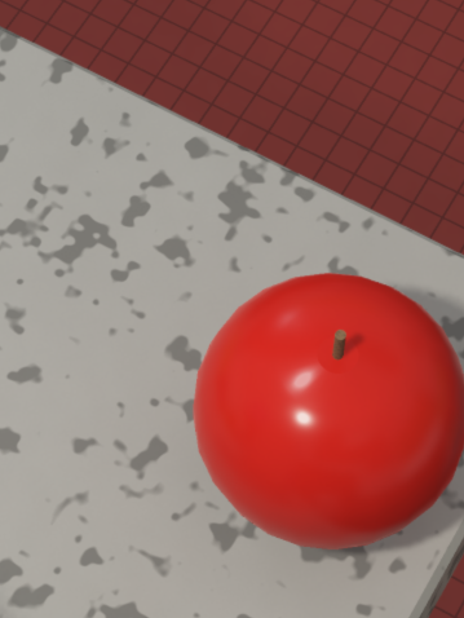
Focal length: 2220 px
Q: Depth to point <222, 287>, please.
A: 575 mm.
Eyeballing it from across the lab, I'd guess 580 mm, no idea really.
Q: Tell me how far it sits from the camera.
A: 575 mm.
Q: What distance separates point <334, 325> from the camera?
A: 504 mm.
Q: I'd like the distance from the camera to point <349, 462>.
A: 497 mm.
